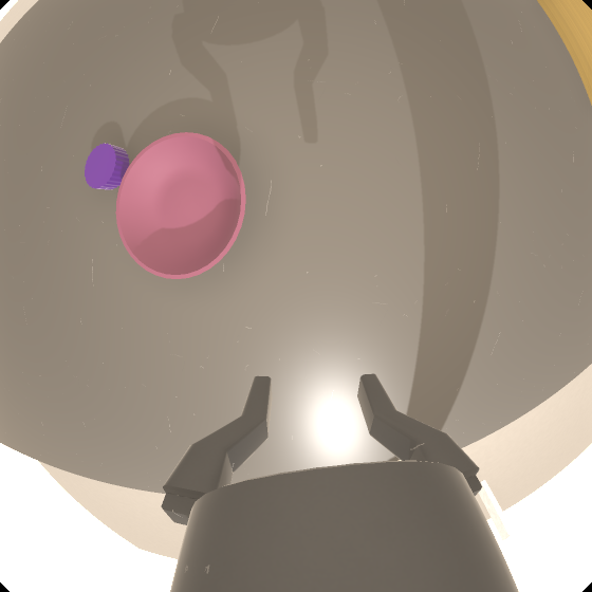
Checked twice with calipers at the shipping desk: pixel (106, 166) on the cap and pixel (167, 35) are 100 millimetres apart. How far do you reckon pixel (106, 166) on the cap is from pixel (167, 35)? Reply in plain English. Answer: From what you told me, 100 millimetres.
